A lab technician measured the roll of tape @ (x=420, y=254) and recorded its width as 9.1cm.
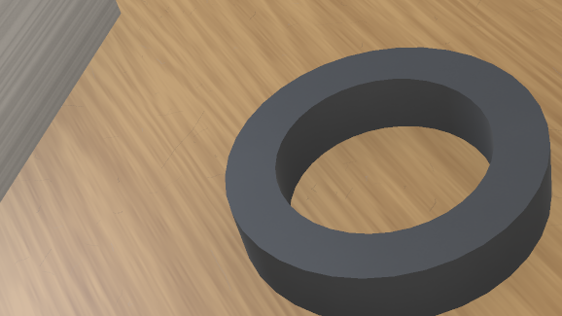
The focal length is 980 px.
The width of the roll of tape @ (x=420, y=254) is 9.1cm.
